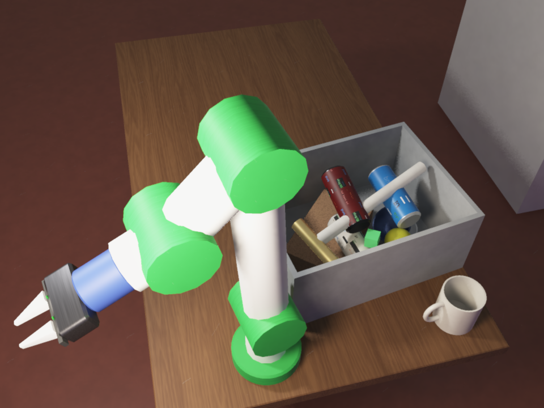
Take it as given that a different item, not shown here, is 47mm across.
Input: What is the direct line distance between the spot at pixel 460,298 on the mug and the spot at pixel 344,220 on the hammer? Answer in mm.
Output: 290
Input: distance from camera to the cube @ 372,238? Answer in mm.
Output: 1104
